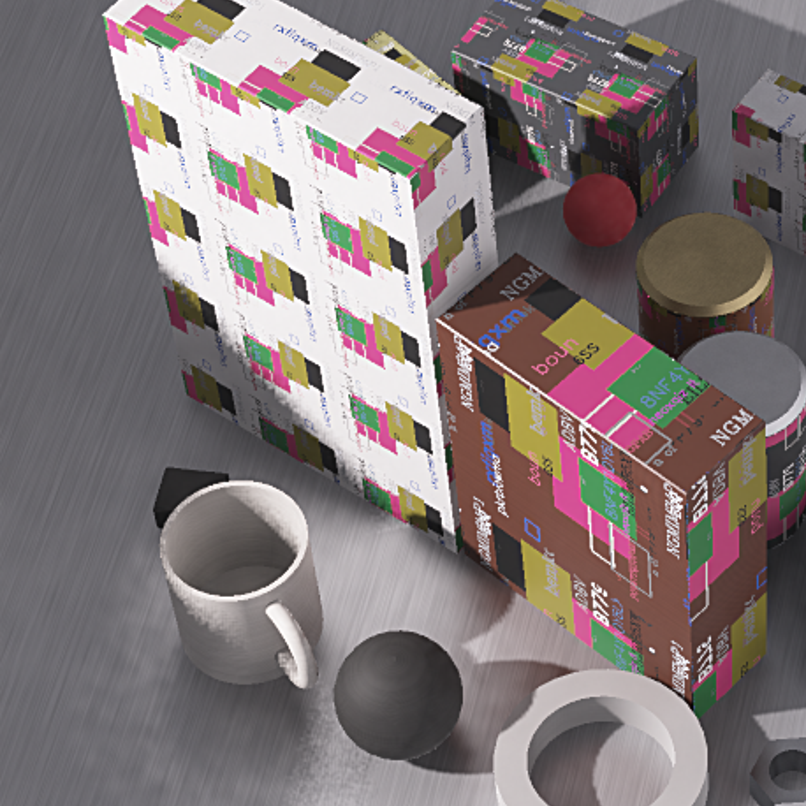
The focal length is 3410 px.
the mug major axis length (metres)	0.1
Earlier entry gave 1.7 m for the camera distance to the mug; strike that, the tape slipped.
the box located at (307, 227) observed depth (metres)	1.7
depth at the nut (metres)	1.8
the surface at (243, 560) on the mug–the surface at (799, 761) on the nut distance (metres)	0.3
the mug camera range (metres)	1.8
